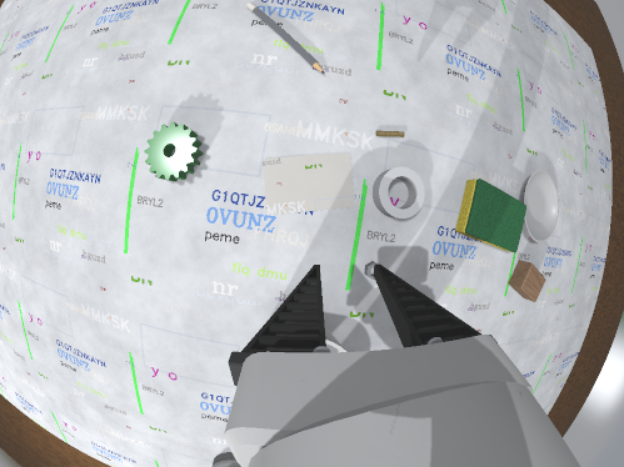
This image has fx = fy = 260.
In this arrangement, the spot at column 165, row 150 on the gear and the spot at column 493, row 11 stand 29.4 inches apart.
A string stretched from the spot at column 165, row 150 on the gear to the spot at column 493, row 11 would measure 29.4 inches.
